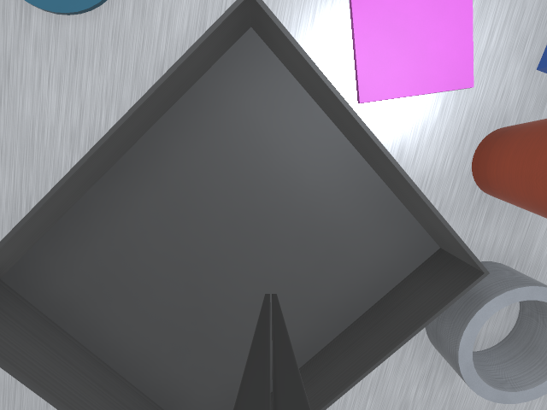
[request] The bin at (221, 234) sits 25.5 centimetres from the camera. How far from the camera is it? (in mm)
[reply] 255 mm
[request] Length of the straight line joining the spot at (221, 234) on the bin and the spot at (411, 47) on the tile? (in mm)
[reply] 198 mm
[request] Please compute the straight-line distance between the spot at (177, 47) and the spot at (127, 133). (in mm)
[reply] 75 mm
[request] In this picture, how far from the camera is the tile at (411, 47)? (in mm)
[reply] 234 mm
